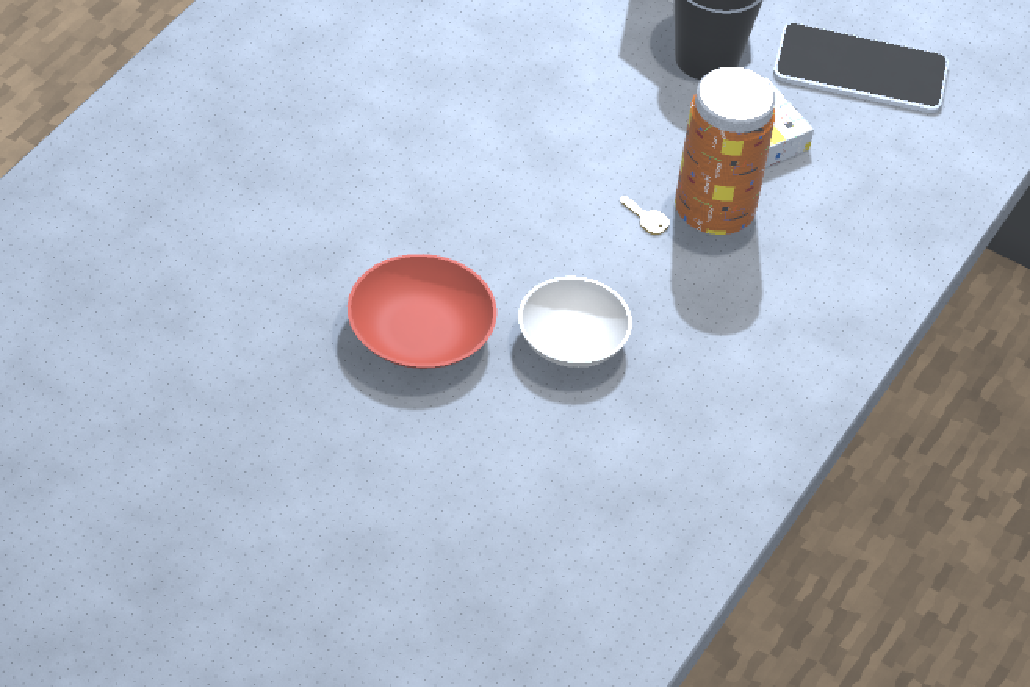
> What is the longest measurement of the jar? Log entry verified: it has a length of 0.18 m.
0.18 m
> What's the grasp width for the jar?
0.08 m
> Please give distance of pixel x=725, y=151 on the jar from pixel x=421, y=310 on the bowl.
0.35 m
